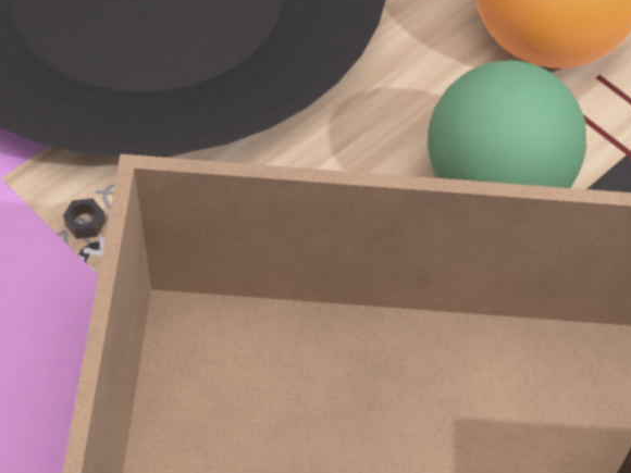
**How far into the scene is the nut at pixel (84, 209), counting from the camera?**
18.2 inches.

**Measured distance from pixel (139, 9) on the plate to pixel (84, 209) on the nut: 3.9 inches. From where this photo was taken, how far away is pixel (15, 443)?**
16.5 inches.

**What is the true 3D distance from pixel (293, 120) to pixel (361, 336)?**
4 inches.

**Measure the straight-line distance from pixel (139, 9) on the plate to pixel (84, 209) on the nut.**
3.9 inches.

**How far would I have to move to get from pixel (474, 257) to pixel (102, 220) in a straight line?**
5.4 inches.

